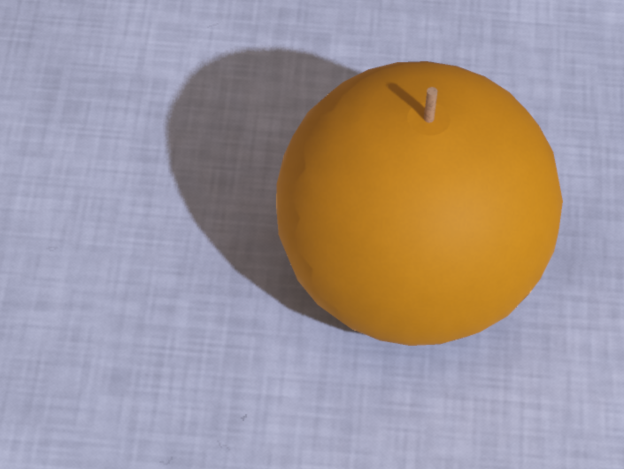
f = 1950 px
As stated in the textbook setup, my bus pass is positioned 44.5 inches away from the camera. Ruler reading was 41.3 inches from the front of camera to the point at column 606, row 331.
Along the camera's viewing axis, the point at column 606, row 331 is 41.3 inches out.
